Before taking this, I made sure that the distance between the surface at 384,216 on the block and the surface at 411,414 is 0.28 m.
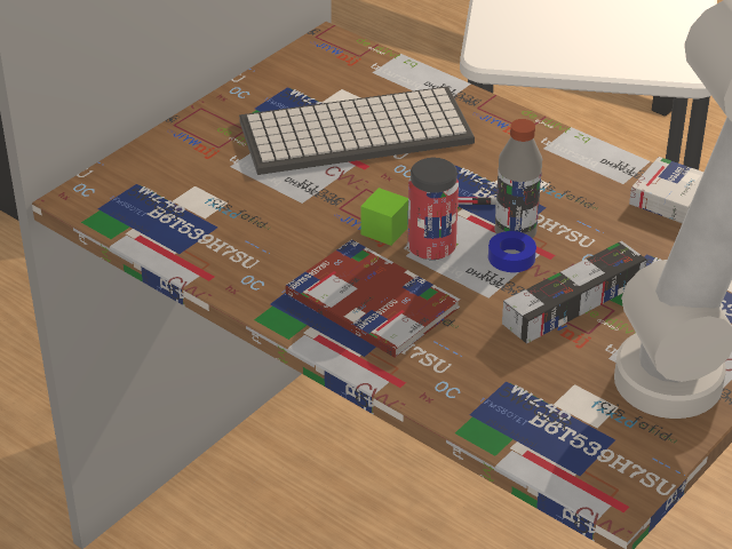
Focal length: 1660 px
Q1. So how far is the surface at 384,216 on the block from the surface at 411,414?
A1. 0.28 m

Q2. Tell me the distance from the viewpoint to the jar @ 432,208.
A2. 1.8 m

